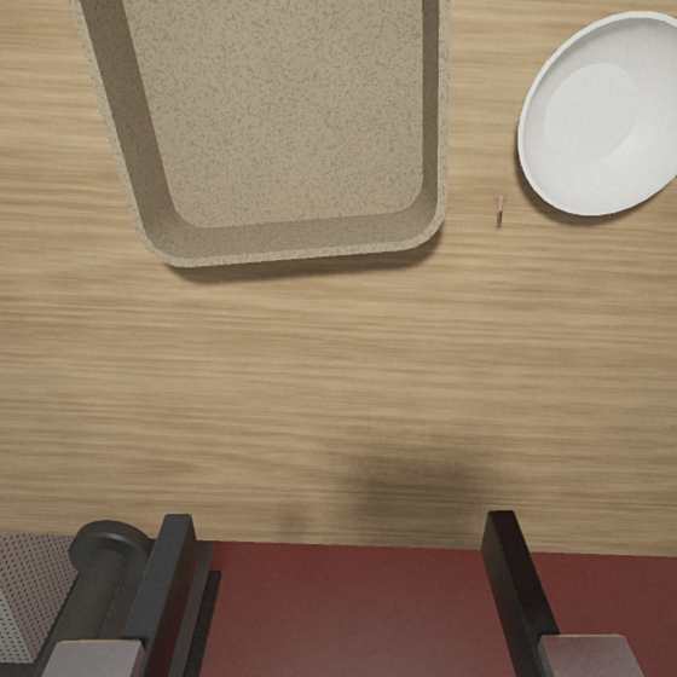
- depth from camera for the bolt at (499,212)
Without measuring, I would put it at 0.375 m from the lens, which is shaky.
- Approx. 0.397 m.
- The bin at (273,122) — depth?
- Approx. 0.368 m.
